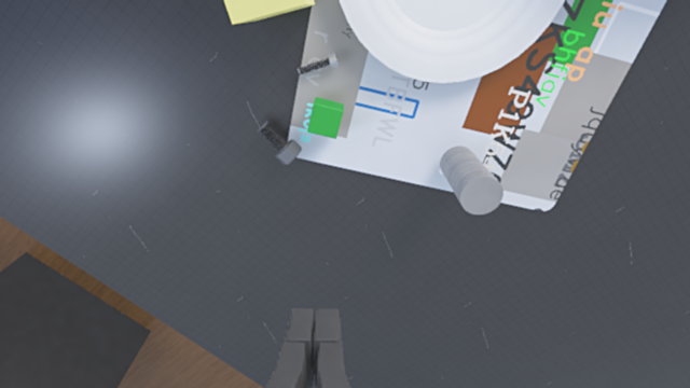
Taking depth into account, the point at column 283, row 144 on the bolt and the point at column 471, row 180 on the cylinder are 19.4 centimeters apart.
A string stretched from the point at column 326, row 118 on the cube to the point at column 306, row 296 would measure 26.4 centimeters.
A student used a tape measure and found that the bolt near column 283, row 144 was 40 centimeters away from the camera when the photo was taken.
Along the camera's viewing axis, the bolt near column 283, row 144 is 40 centimeters out.
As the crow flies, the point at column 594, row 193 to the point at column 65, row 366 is 167.6 centimeters.
